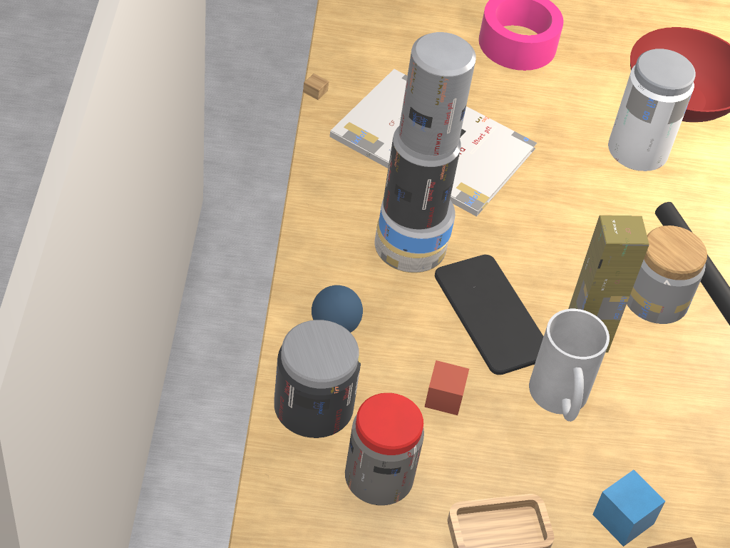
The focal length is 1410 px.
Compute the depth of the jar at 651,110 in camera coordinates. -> 5.6ft from the camera.
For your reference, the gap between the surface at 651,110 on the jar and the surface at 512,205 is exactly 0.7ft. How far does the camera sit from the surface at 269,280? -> That's 8.4ft.
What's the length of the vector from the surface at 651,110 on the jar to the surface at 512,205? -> You said it's 0.7ft.
